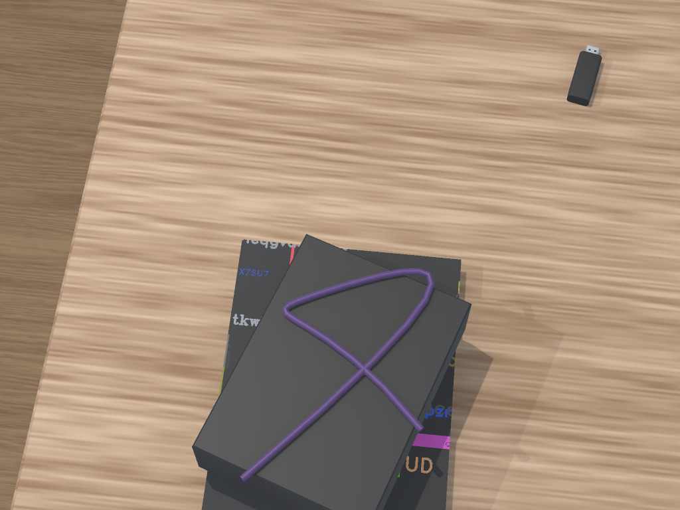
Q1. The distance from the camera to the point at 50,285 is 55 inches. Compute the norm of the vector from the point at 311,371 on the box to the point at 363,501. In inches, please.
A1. ~2.6 inches

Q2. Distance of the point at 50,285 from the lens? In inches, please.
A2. 55 inches

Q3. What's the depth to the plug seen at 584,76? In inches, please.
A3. ~27.6 inches

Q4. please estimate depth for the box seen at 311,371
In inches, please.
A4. ~22.9 inches

